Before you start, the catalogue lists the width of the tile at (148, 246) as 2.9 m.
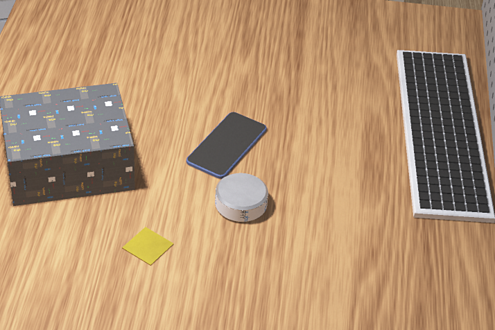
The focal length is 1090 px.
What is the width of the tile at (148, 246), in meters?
2.9 m can't be right. It looks like about 0.06 m.
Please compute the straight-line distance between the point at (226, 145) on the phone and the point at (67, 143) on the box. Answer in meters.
0.29 m.
